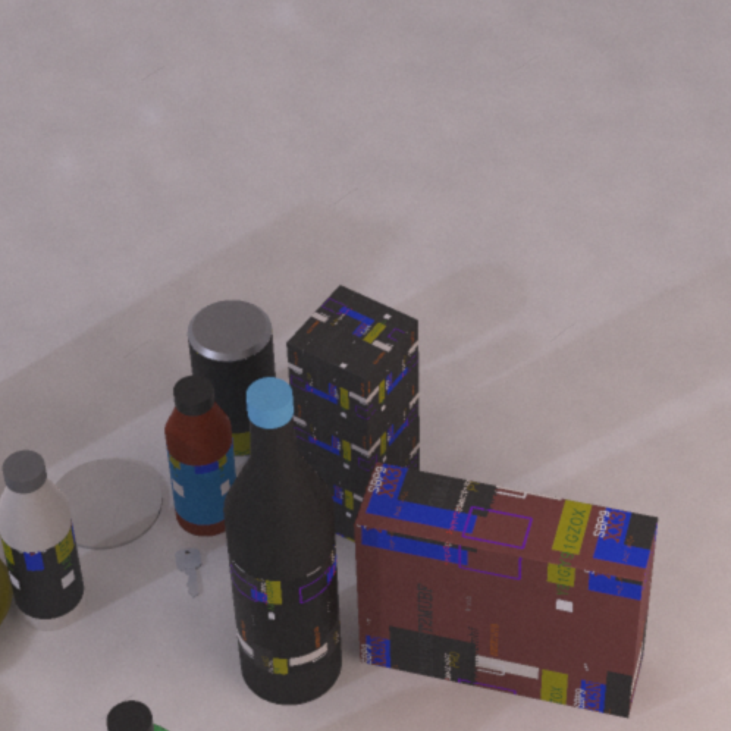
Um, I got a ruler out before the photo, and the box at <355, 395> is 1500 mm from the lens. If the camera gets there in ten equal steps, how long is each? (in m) That comes to 0.15 m.
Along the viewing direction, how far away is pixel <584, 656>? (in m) The scene depth at pixel <584, 656> is 1.48 m.
